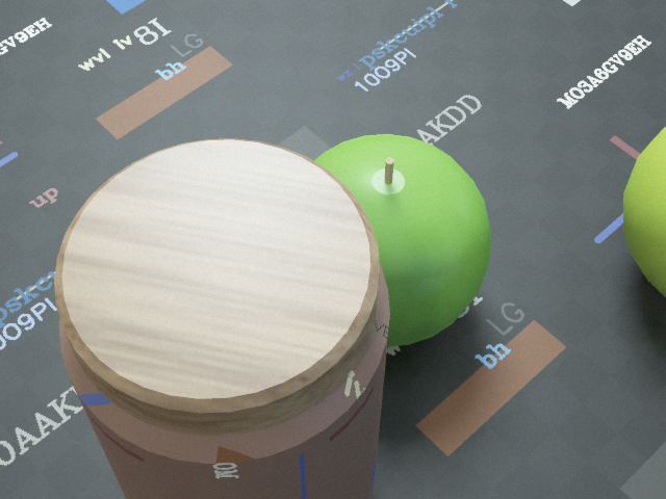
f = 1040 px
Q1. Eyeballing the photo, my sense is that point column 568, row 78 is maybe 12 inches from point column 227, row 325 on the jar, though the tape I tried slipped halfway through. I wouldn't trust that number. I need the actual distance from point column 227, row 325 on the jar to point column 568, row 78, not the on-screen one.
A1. 10.5 inches

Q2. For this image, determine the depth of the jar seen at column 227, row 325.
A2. 8.1 inches

